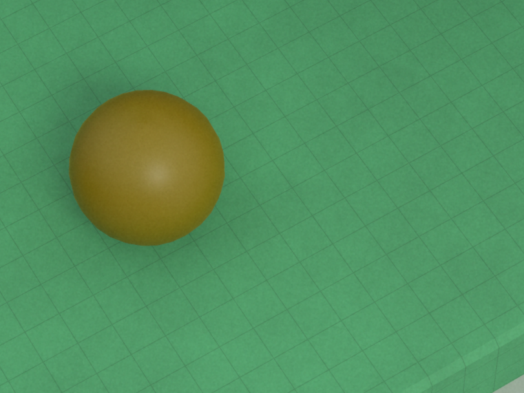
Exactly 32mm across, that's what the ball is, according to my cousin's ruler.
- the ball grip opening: 32mm.
